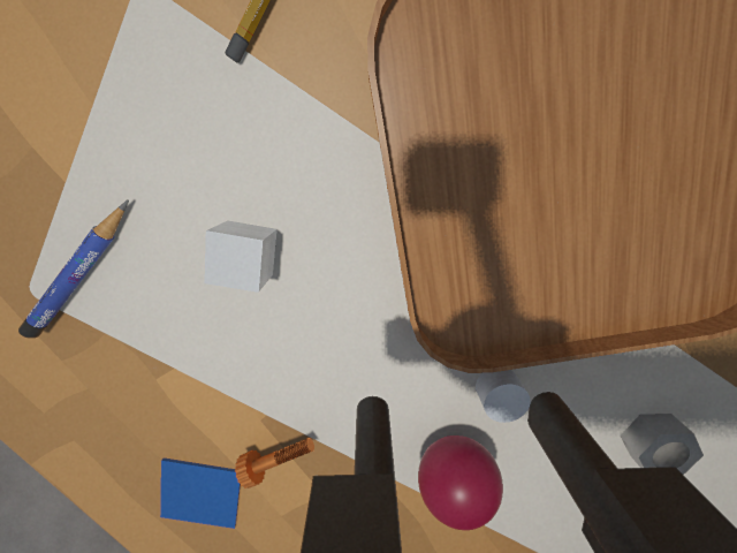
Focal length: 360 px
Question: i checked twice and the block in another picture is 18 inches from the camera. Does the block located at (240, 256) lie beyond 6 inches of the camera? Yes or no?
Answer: Yes.

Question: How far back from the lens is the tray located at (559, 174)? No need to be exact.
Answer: 8 inches.

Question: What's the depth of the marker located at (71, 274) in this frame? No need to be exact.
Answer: 9 inches.

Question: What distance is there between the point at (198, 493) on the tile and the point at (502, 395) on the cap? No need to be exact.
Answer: 10 inches.

